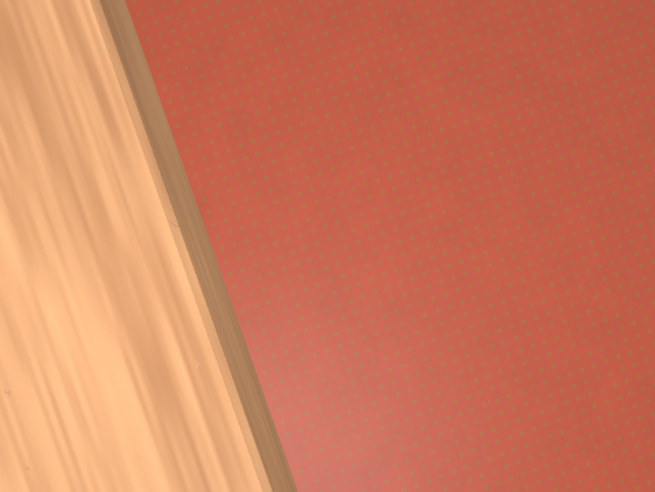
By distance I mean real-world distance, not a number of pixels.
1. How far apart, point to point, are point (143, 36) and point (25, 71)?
Approx. 783 millimeters
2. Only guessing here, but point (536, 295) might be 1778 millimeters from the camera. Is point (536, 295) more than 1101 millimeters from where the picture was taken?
No
